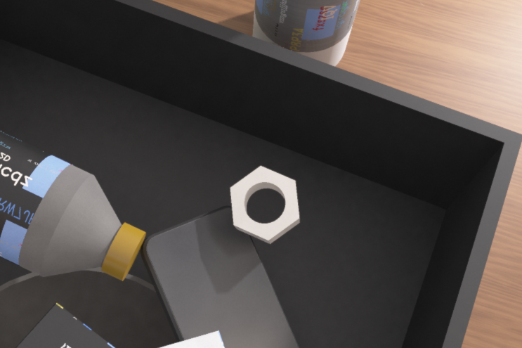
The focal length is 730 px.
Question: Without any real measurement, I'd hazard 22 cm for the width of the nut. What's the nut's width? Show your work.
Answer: Depth ~ 42.4 cm
Endpoints: (232, 208), (297, 201)
Size in pixels = sqrt((297 - 232)**2 + (208 - 201)**2) = 65 px
True size = depth * size in pixels / focal length = 42.4 * 65 / 730 = 3.8 cm
